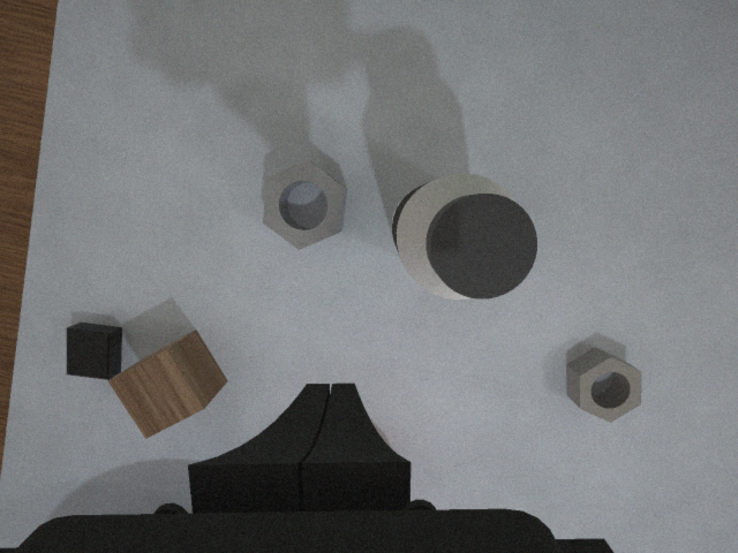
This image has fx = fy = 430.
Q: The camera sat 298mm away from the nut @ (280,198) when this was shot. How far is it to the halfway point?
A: 149mm
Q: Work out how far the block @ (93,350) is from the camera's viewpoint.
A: 326mm
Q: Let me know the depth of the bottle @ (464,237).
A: 168mm
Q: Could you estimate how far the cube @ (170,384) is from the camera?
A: 296mm
